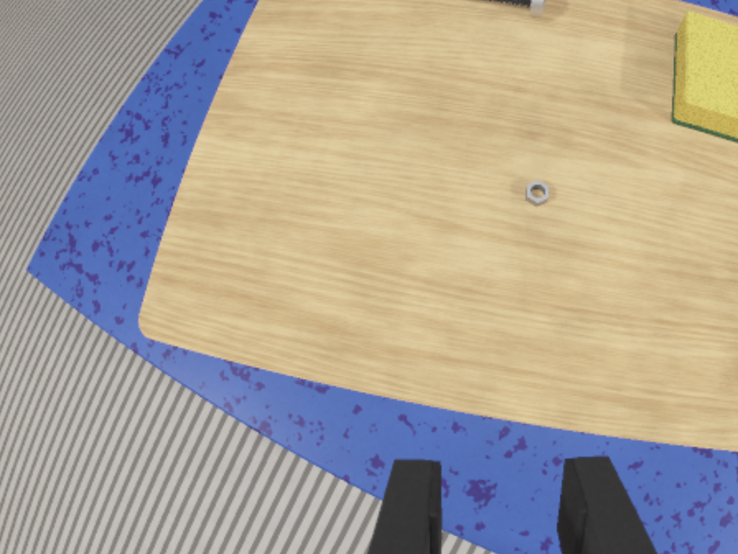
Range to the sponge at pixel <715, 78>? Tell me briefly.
Looks like 352 mm.
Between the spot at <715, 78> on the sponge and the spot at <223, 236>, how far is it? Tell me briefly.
I'd say 409 mm.
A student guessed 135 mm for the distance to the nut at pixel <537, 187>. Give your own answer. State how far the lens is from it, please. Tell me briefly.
Looks like 384 mm.
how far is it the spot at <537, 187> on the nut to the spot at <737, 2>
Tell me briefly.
About 315 mm.
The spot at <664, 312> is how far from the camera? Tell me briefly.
Approximately 348 mm.
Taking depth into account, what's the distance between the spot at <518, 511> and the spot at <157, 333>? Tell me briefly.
About 294 mm.
